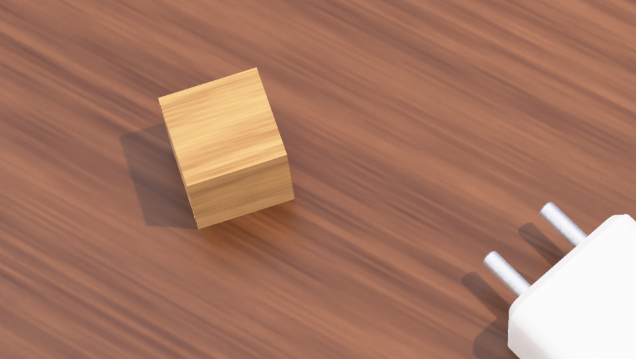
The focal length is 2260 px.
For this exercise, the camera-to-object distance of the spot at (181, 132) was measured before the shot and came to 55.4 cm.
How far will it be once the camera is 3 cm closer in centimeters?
52.4 cm

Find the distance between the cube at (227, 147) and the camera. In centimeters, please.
Approx. 55.1 cm

